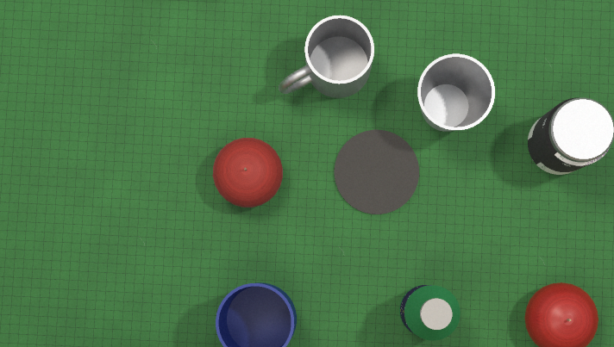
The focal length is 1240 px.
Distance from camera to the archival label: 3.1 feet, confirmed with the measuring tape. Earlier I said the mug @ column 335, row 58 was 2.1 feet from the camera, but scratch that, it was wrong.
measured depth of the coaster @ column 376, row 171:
4.4 feet.
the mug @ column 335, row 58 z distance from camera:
4.4 feet.
